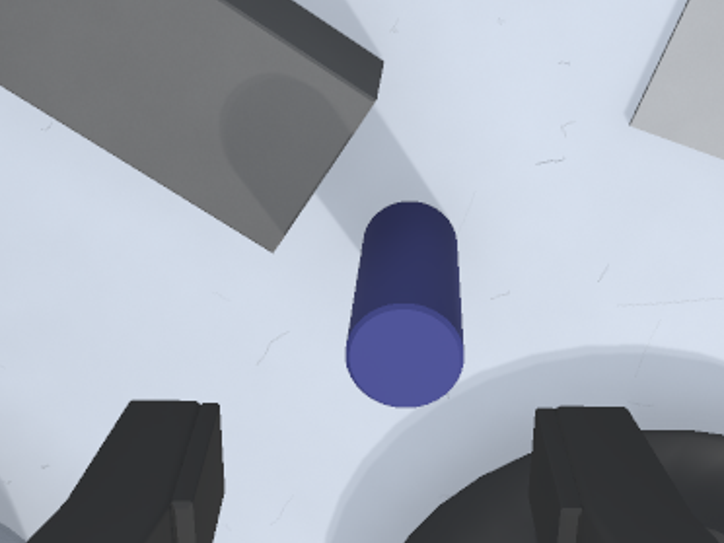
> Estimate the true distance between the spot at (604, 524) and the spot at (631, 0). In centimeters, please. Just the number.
23.1
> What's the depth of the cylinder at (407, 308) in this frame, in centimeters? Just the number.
25.1
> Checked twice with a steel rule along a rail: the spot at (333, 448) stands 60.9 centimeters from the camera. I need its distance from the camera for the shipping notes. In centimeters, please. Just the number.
60.9
